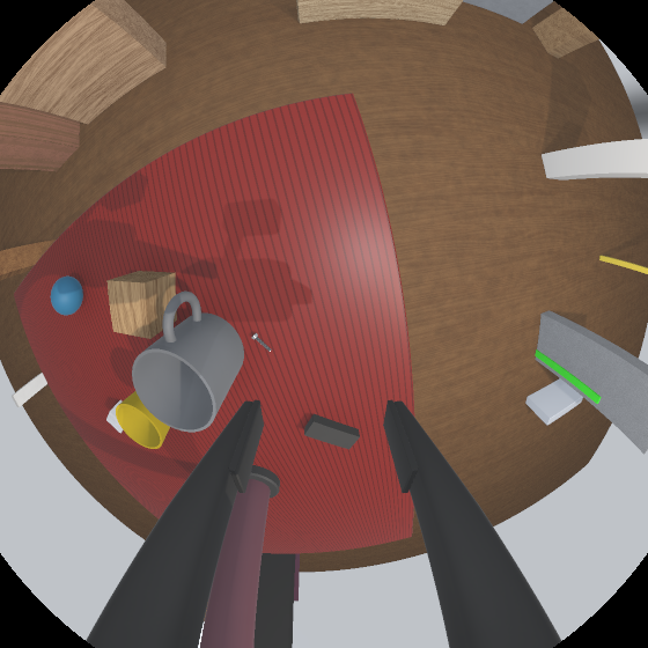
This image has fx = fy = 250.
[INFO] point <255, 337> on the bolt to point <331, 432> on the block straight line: 160 millimetres.
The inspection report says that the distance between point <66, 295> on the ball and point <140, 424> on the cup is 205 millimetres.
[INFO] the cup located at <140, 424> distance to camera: 224 millimetres.
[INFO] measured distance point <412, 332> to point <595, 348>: 1044 millimetres.
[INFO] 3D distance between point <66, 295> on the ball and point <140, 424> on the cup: 205 millimetres.
